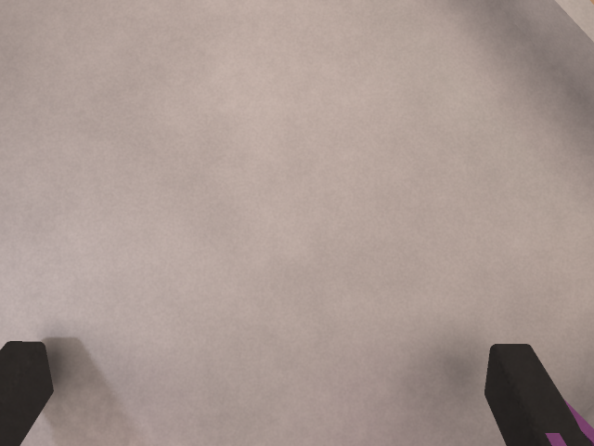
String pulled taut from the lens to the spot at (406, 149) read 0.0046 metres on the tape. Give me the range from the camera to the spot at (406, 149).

Roughly 0.167 metres. The 0.0046 metres figure must have the wrong number or unit.

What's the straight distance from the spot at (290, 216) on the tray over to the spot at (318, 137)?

0.024 metres.

